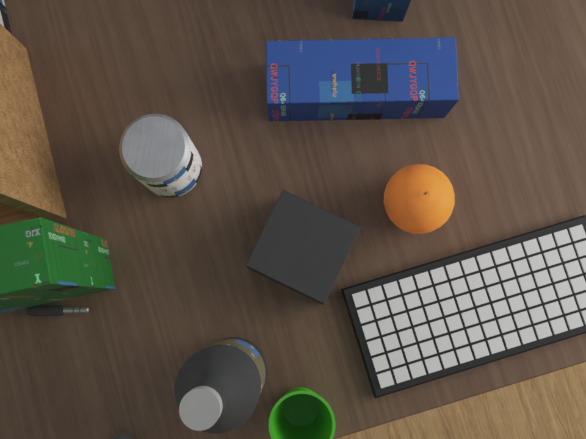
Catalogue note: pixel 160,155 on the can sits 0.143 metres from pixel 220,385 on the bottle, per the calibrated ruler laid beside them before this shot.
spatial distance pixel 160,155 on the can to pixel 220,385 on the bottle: 0.143 metres
